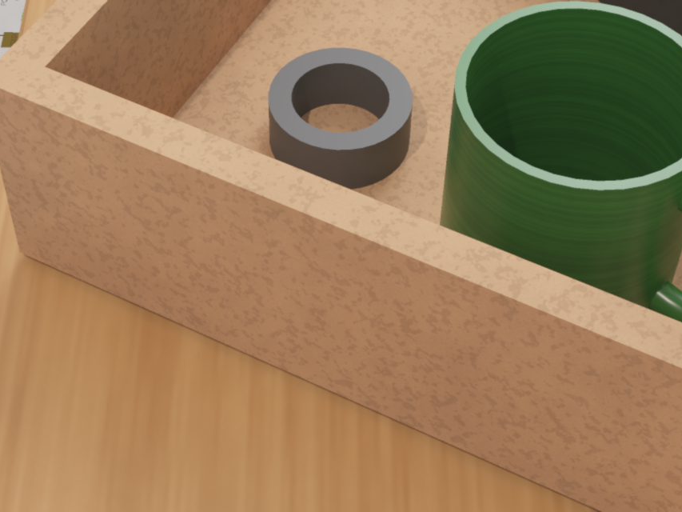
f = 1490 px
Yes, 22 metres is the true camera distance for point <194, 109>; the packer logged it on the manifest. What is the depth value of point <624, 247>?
0.401 metres
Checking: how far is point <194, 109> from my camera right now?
It looks closer to 0.507 metres, so I'd double-check that 22 metres.
